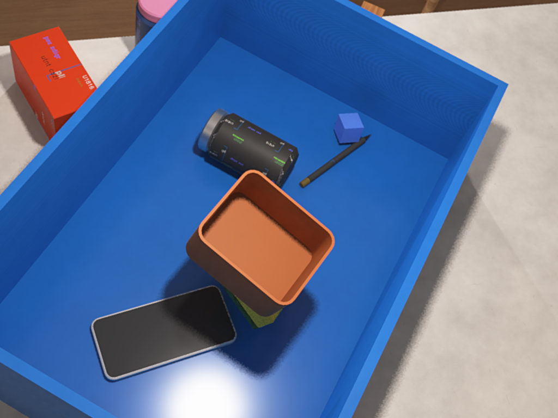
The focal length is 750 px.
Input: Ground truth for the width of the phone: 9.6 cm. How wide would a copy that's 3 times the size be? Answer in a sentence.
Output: That would be 28.8 cm.
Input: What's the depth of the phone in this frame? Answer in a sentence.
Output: The camera is 111.4 cm from the phone.
